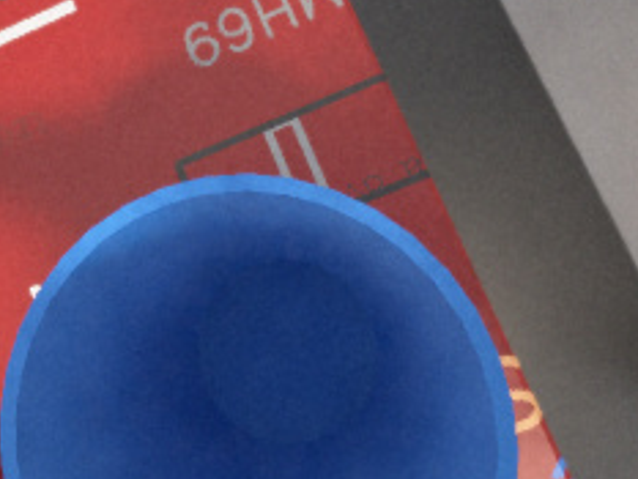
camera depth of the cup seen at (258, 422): 24.3cm
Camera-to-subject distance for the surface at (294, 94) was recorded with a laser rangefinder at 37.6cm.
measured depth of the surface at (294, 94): 37.6cm
